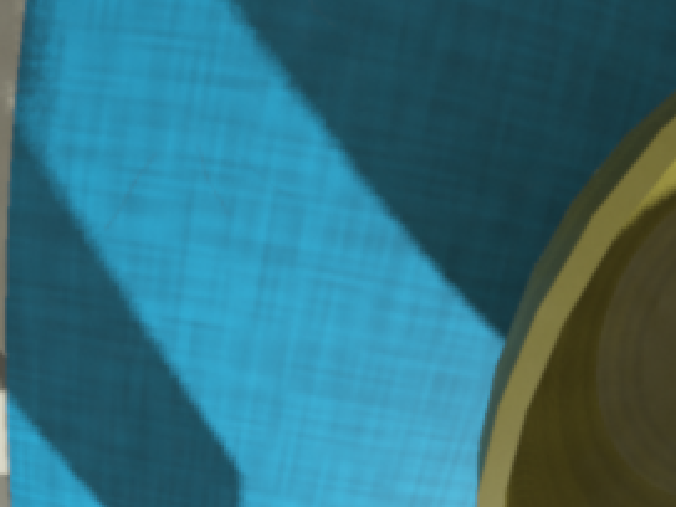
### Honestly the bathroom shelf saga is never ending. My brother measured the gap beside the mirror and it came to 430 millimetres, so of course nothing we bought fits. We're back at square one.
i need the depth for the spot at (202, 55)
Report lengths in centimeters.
10.7

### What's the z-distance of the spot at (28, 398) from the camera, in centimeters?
12.3

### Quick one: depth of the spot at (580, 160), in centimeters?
11.1

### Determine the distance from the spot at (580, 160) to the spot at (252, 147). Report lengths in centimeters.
5.2

